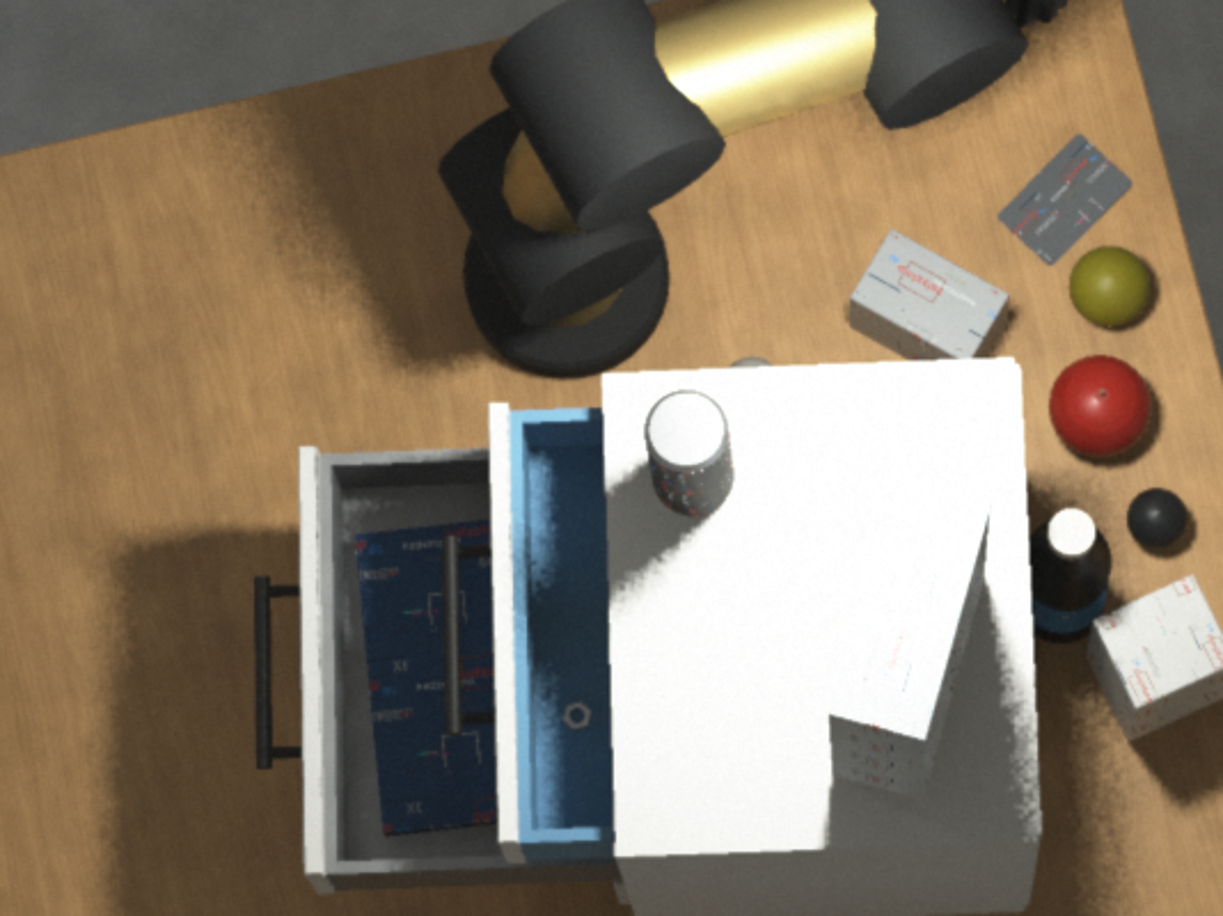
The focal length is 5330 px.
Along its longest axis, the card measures 0.08 m.
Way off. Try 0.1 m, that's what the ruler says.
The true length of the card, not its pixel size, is 0.1 m.
